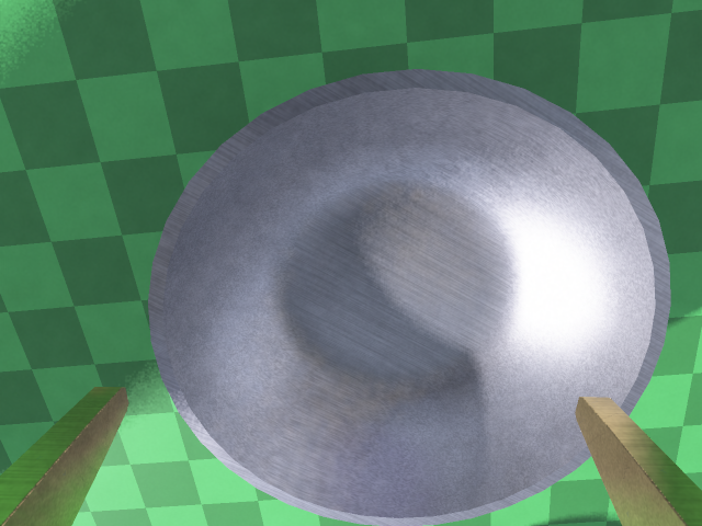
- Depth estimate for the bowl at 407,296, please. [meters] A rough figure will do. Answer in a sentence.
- Measured from the camera, the bowl at 407,296 is 0.13 m away.
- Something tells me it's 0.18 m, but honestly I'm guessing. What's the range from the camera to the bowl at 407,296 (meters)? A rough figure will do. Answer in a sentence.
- The distance from the camera to the bowl at 407,296 is 0.13 m.
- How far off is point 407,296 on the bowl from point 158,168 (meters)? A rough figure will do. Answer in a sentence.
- Point 407,296 on the bowl and point 158,168 are 0.07 m apart.
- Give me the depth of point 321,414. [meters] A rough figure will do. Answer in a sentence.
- The depth of point 321,414 is 0.13 m.
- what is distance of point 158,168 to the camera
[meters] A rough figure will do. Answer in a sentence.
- Relative to the camera, point 158,168 sits at a depth of 0.12 m.
